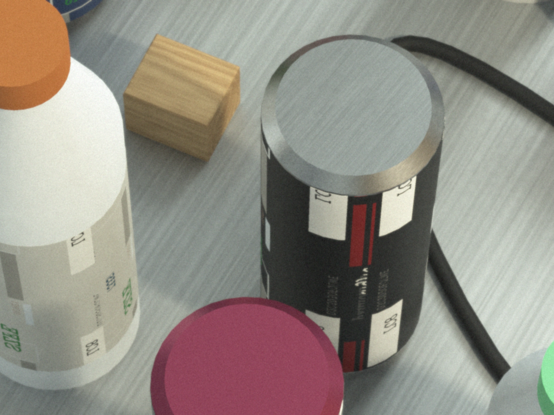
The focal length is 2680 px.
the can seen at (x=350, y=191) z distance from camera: 75.9 cm
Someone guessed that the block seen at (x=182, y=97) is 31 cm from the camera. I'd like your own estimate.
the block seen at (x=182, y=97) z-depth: 89.4 cm
